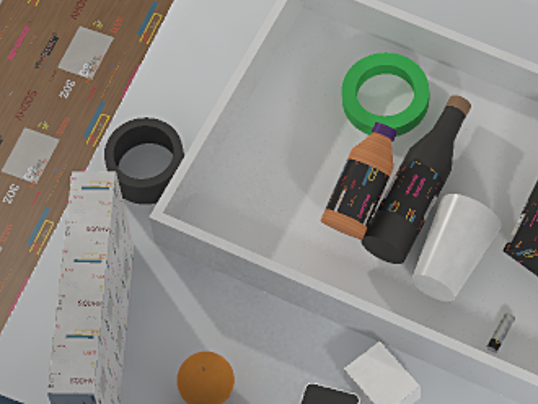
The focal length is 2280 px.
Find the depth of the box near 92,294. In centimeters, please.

Roughly 261 centimetres.

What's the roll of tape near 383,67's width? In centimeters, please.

Roughly 11 centimetres.

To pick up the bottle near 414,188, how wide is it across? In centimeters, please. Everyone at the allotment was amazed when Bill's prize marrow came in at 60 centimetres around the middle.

Roughly 6 centimetres.

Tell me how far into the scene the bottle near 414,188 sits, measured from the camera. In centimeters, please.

Roughly 283 centimetres.

